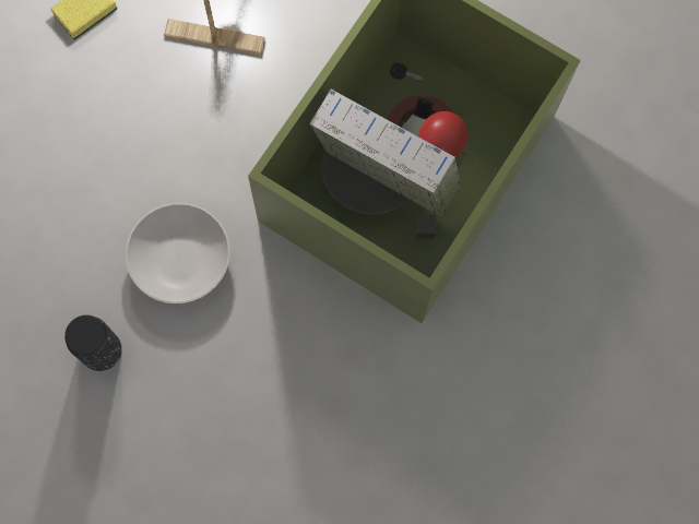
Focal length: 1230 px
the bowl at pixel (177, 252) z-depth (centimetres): 189
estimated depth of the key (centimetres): 197
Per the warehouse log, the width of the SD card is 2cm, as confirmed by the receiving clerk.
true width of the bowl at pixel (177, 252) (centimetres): 16
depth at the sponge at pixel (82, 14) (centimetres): 197
